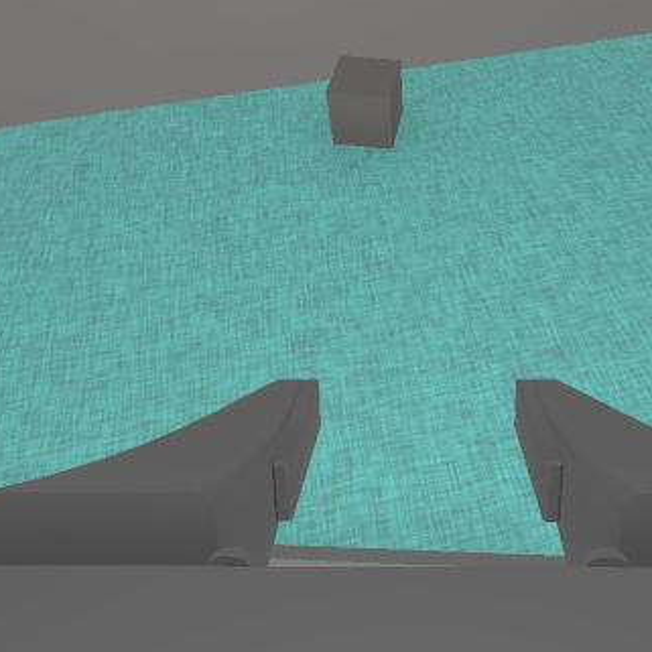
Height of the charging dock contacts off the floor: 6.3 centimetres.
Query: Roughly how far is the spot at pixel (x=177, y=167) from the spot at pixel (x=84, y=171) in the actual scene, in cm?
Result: I'd say 5.9 centimeters.
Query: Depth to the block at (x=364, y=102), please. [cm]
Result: Maybe 35.8 centimeters.
